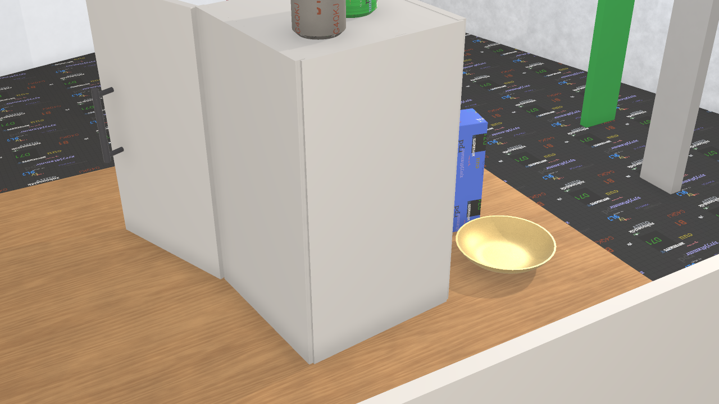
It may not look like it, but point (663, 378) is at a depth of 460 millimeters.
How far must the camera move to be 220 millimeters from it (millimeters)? That comes to 240 millimeters.
